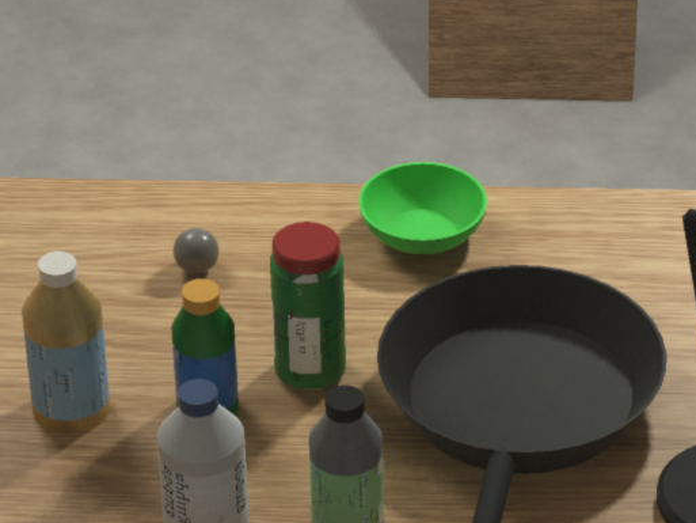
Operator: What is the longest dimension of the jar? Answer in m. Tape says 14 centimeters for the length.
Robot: 0.14m end to end.
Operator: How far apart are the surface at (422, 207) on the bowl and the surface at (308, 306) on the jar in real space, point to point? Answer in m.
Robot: Straight line: 0.27m.
